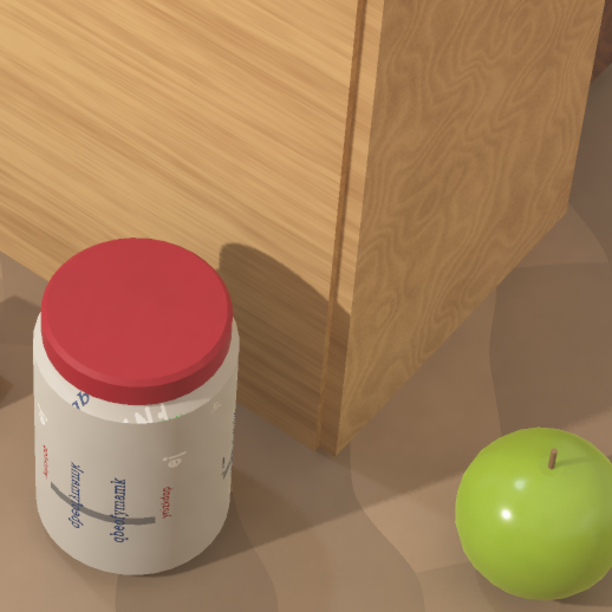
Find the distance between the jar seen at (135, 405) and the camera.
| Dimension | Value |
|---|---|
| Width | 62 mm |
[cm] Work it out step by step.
Actual span = 6.2 cm (from the question)
Endpoints: (34, 406), (234, 406)
Apparent span = 234 − 34 = 200 px
Focal length ≈ 2980 px
Distance from the camera = focal length × actual span / apparent span = 2980 × 6.2 / 200 = 92.4 cm
